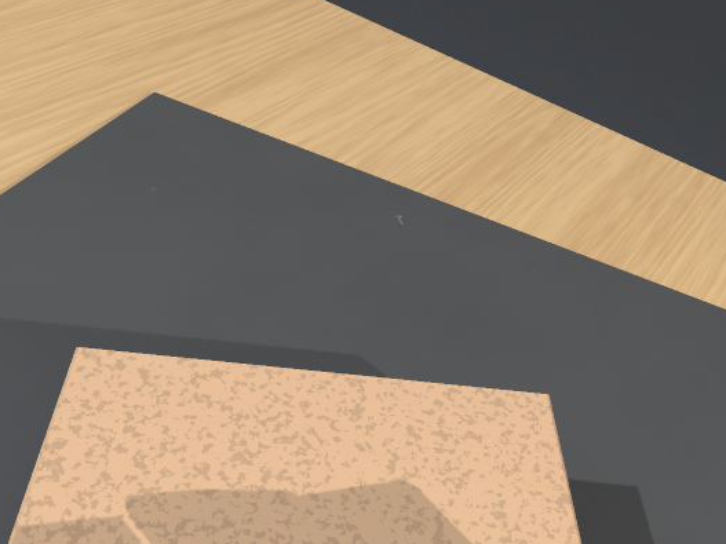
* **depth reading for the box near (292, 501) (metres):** 0.148
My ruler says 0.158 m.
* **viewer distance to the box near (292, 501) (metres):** 0.158
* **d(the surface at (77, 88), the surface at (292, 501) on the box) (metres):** 0.211
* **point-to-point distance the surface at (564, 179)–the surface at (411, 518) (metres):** 0.191
